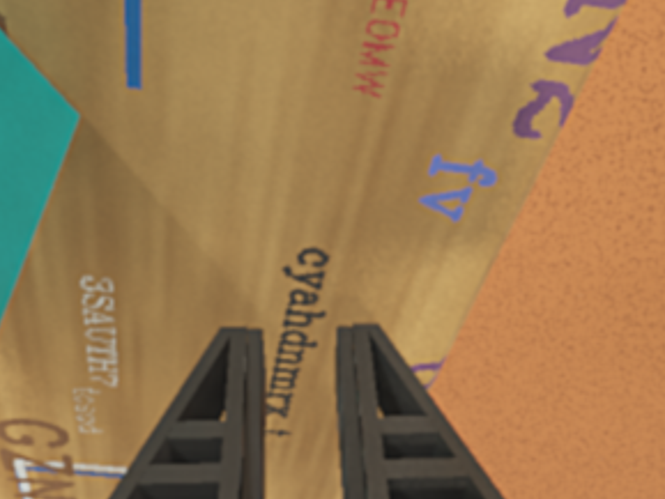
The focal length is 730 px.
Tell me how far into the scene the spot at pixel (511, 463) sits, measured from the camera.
184cm
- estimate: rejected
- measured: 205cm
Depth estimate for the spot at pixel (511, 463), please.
205cm
